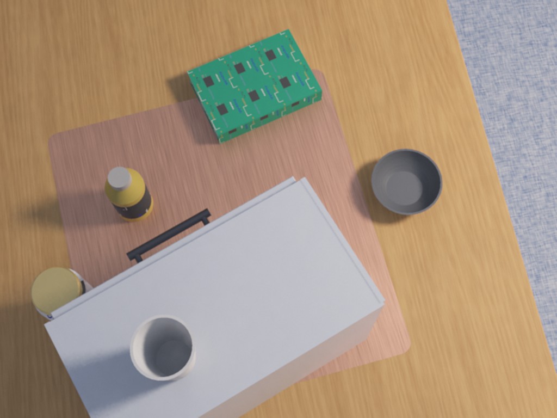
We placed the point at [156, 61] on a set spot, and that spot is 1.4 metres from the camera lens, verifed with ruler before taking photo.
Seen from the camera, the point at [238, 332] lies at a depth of 0.97 metres.
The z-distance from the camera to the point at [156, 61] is 1.4 metres.
